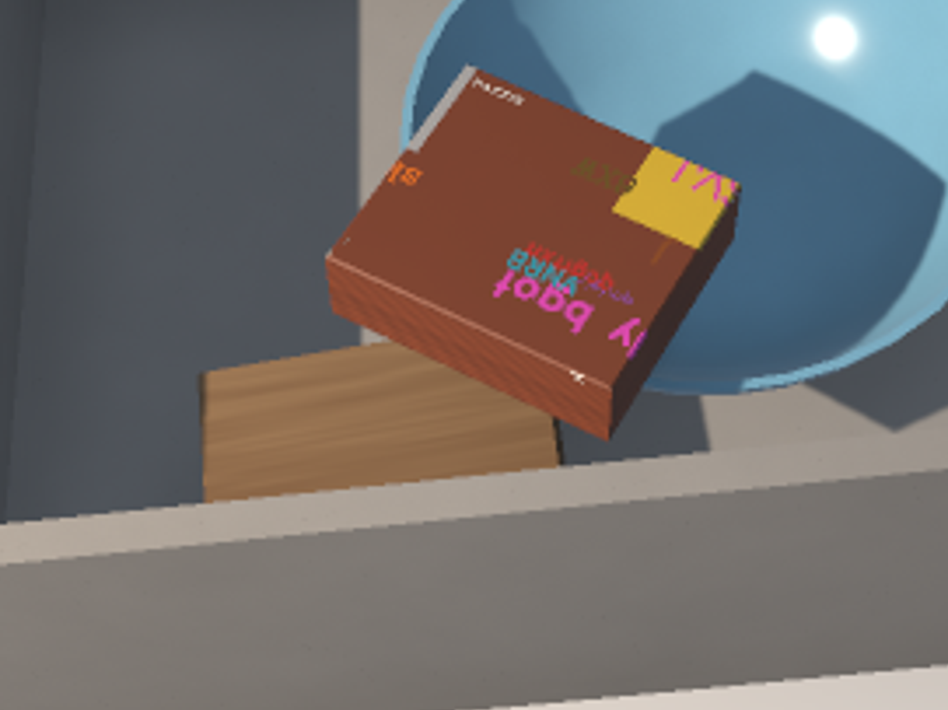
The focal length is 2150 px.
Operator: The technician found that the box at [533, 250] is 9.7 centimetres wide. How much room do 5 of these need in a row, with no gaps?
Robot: 48.5 centimetres
